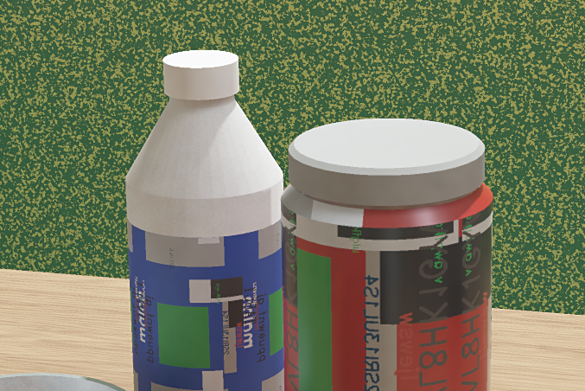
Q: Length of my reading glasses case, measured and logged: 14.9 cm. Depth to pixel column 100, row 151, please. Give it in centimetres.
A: 137.5 cm
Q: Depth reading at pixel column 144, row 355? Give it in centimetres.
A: 91.8 cm
